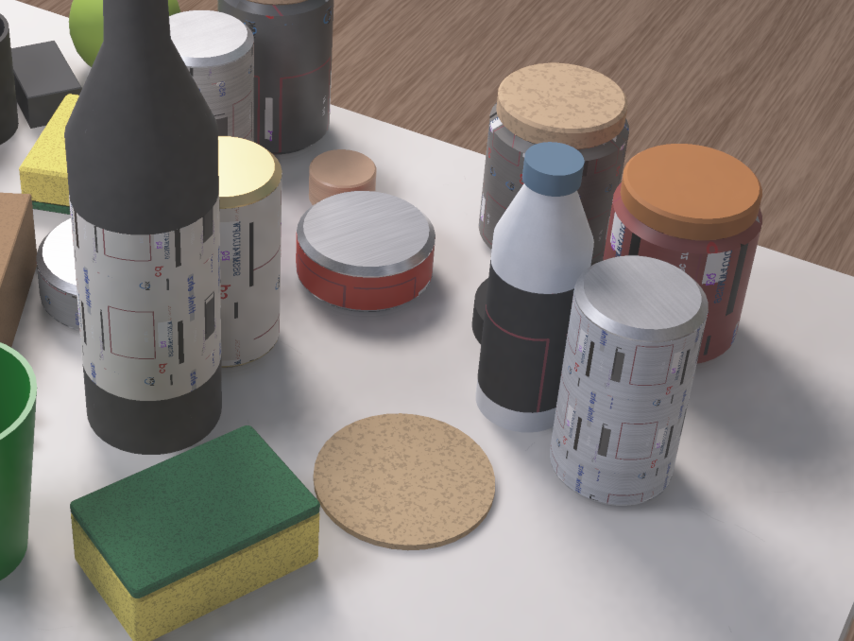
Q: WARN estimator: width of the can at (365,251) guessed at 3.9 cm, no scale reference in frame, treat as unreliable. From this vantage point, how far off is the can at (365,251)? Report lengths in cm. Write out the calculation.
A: Real size ~ 8.3 cm
Edges: (296, 251), (434, 251)
Size in the image = 434 - 296 = 138 px
Focal length ~ 1630 px
Depth = focal length * real size / size in the image = 1630 * 8.3 / 138 = 98.0 cm
